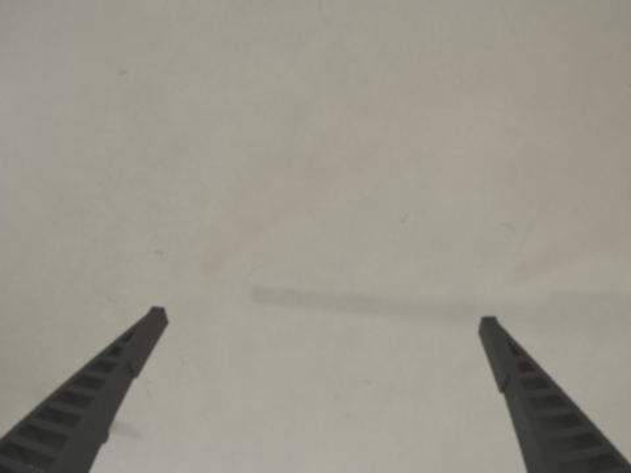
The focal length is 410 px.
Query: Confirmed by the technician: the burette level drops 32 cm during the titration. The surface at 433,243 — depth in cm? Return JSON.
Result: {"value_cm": 13.5}
